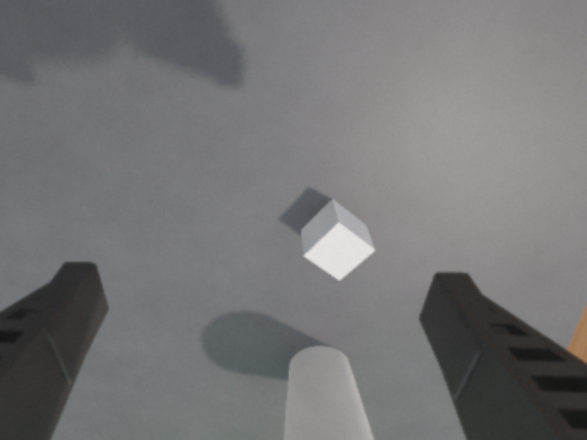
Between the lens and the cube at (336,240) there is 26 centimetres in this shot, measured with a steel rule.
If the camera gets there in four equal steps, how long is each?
6.5 centimetres
